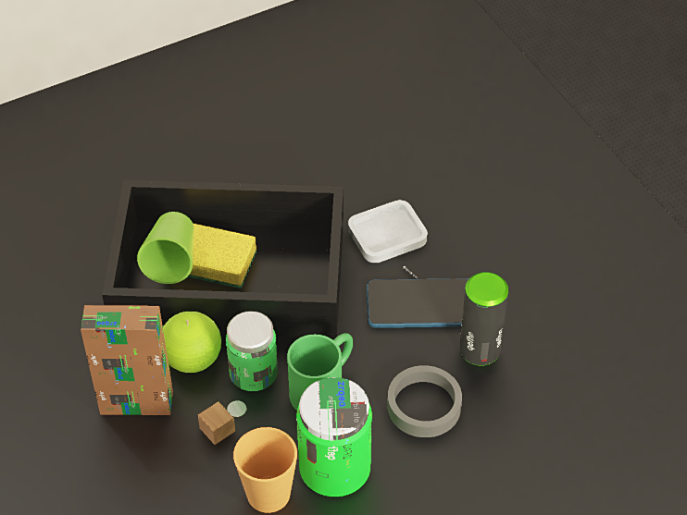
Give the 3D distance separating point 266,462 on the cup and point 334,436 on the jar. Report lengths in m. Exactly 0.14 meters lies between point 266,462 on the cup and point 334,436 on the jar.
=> The stated value is 0.14m.
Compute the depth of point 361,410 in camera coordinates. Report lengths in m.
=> That's 1.75m.
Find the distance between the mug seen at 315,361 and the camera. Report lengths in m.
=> 1.93m from the camera.
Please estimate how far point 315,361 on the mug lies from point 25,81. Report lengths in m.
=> Straight line: 0.7m.
